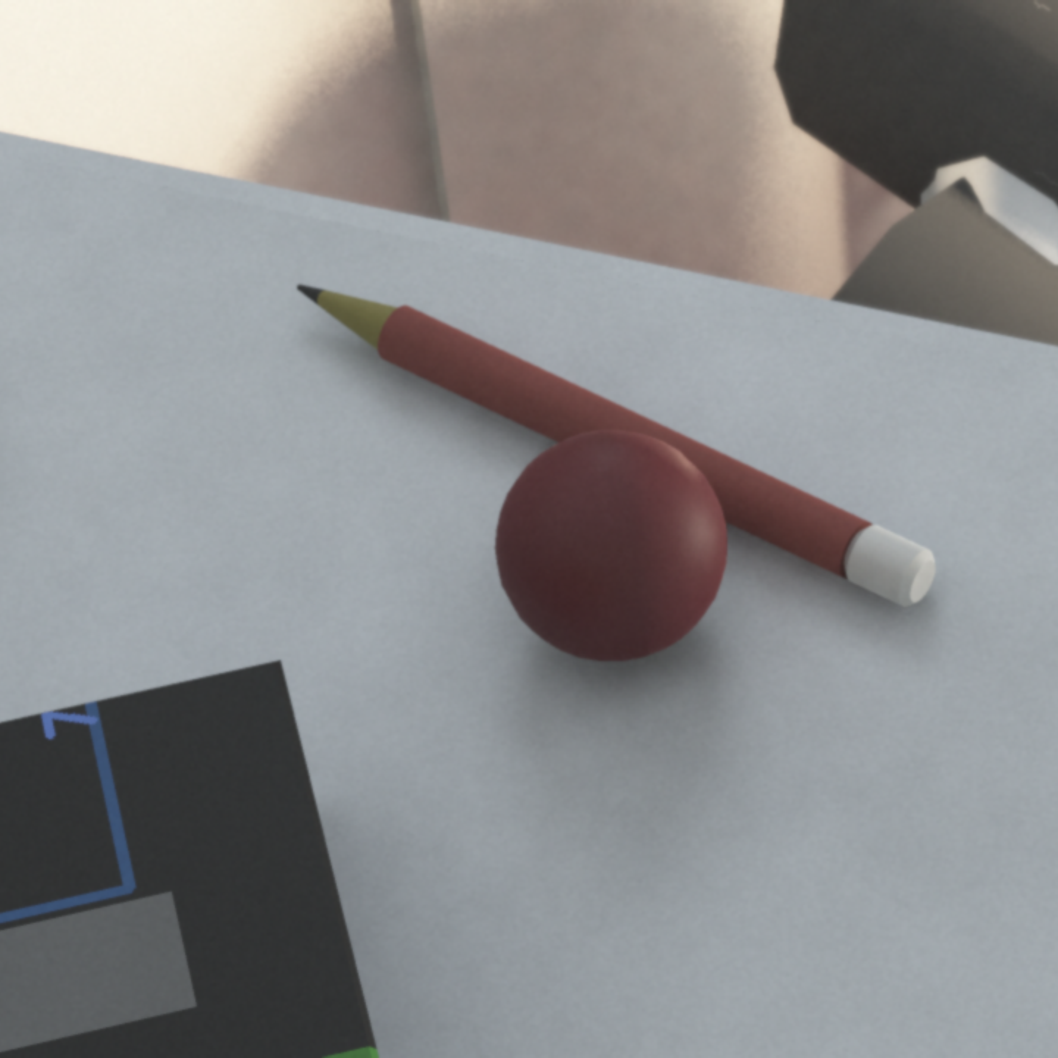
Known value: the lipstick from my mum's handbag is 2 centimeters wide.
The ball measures 2.7 centimeters across.
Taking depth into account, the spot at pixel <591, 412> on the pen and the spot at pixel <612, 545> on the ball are 4.1 centimeters apart.
